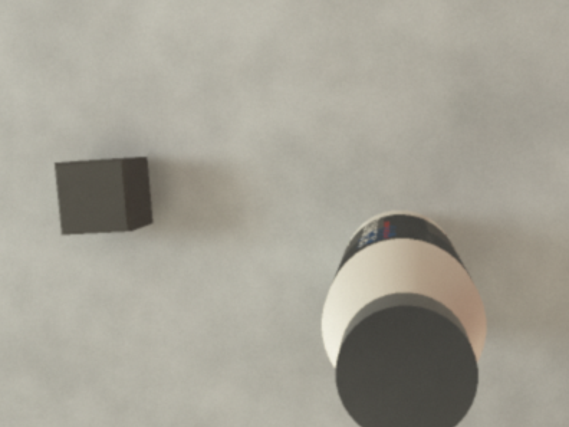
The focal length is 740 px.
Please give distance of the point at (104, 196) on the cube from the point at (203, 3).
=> approx. 8.2 cm
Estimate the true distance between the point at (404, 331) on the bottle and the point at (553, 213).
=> approx. 14.3 cm
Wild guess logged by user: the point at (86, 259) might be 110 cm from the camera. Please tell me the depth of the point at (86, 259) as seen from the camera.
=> approx. 29.9 cm
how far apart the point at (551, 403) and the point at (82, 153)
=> approx. 20.7 cm
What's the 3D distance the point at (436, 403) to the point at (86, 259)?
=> approx. 18.5 cm
